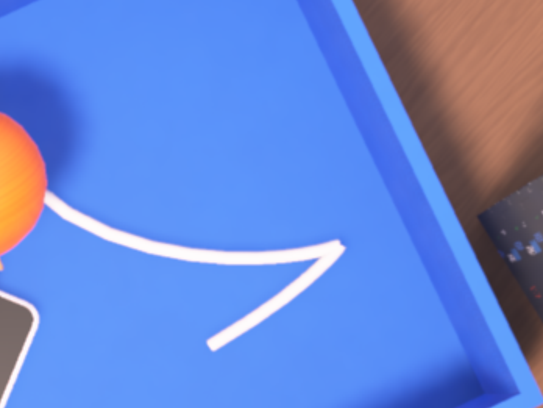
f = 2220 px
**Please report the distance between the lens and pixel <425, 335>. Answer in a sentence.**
The camera sees pixel <425, 335> at a depth of 114.8 cm.

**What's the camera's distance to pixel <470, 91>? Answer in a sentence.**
Pixel <470, 91> is at a depth of 116.3 cm.

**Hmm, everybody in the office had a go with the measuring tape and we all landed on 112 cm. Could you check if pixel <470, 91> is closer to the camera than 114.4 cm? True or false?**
true

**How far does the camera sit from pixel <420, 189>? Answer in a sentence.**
The range from the camera to pixel <420, 189> is 100.5 cm.

